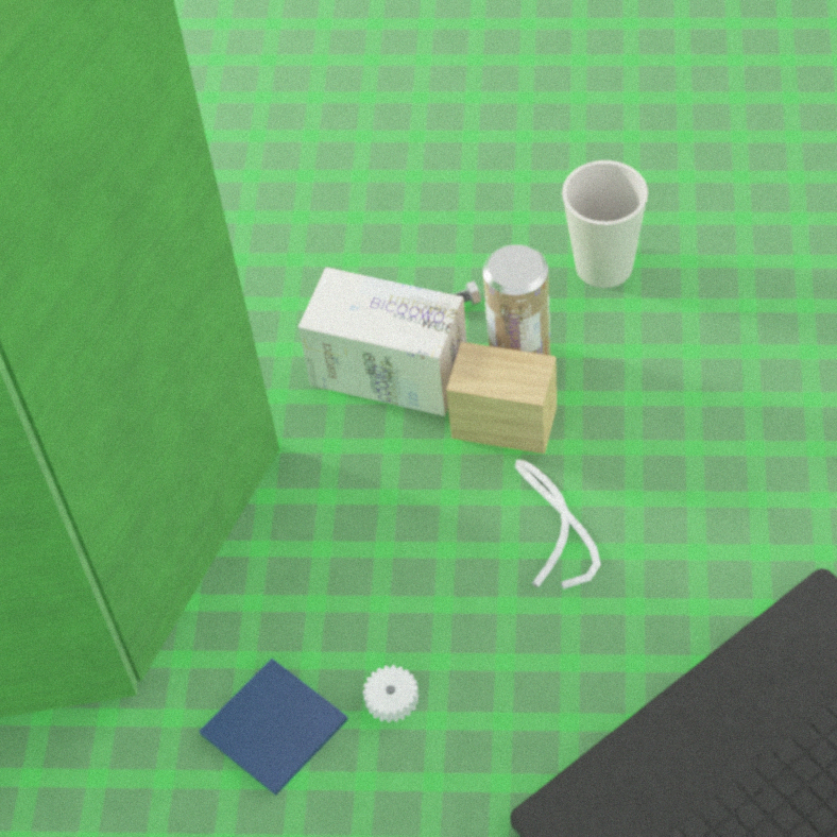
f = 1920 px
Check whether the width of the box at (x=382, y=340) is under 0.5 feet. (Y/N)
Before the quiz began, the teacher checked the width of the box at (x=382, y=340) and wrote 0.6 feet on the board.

N

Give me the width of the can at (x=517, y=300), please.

0.2 feet wide.

